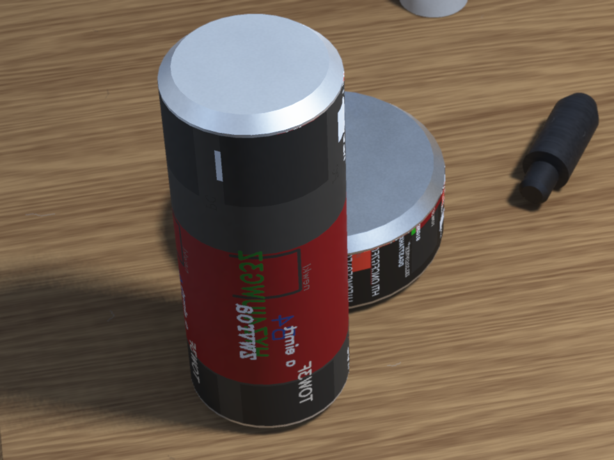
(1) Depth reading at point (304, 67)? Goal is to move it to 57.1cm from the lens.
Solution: approx. 50.1cm
